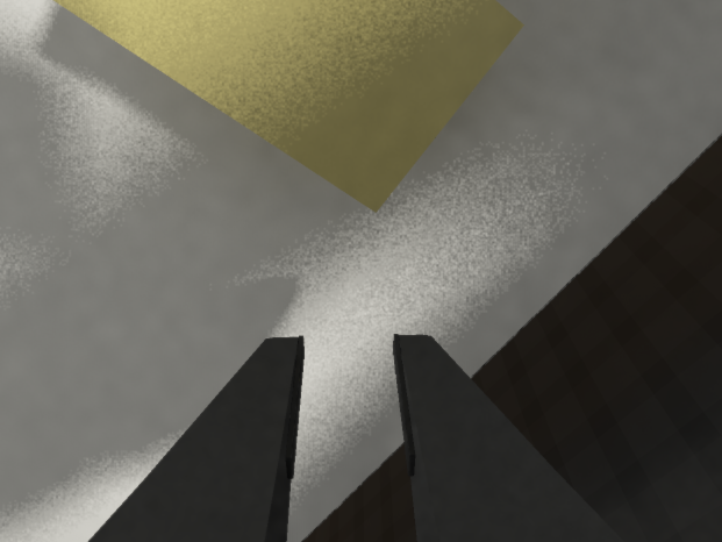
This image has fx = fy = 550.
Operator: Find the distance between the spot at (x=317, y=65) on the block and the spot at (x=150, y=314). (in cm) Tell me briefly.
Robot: ~10.6 cm
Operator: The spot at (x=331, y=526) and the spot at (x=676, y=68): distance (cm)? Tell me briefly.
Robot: My estimate is 27.2 cm.
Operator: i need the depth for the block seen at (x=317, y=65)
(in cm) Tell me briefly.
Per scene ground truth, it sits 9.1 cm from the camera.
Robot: That's 9.1 cm.
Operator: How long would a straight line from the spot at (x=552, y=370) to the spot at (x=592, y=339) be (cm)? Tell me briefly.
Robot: Straight line: 2 cm.
